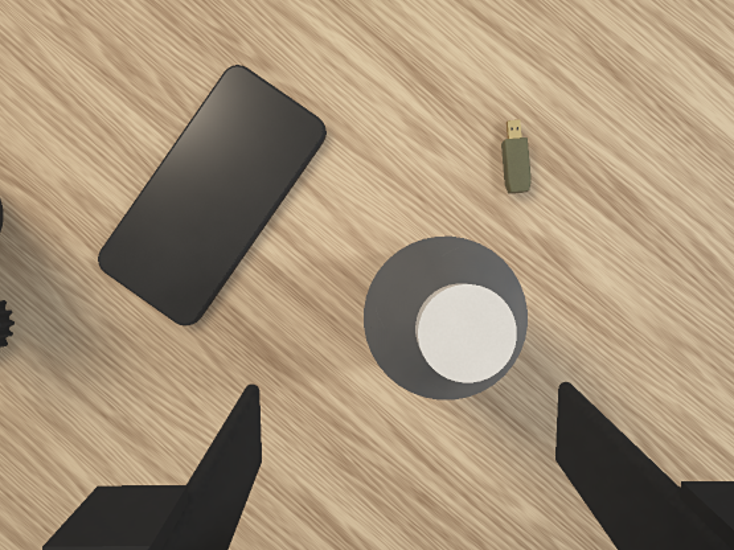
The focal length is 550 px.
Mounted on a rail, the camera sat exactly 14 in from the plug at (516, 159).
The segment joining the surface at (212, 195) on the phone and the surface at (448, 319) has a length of 9.4 in.
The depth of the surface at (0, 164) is 14.8 in.
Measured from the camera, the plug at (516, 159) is 14 in away.
